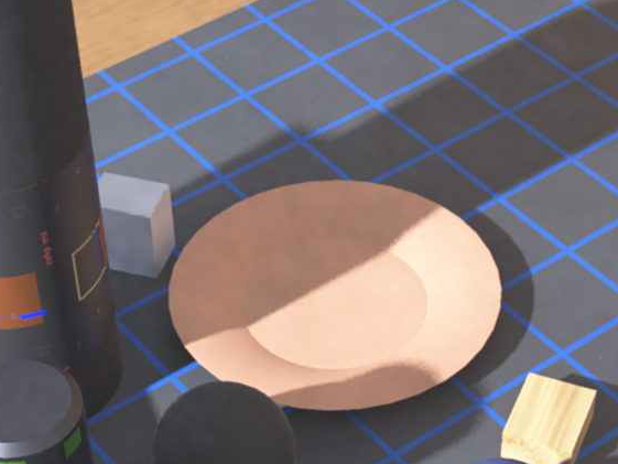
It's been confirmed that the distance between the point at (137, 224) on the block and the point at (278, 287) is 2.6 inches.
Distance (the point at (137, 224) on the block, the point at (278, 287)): 2.6 inches
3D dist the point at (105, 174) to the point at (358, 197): 4.5 inches
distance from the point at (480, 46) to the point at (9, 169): 13.6 inches
